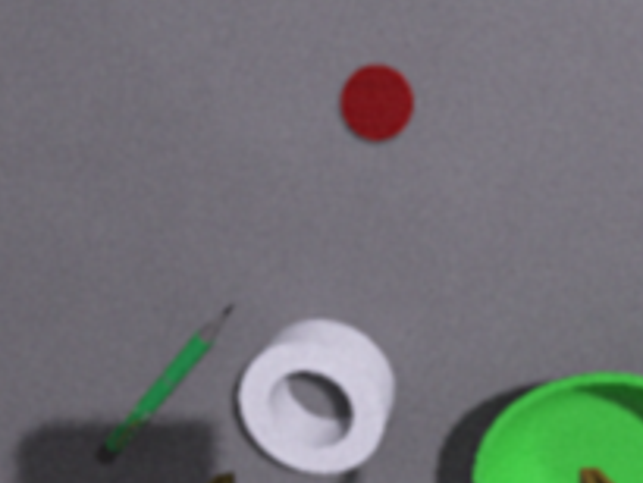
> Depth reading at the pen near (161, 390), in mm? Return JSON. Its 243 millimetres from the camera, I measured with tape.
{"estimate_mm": 243}
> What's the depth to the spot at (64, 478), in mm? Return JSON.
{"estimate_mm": 280}
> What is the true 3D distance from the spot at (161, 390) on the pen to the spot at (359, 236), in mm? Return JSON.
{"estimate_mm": 92}
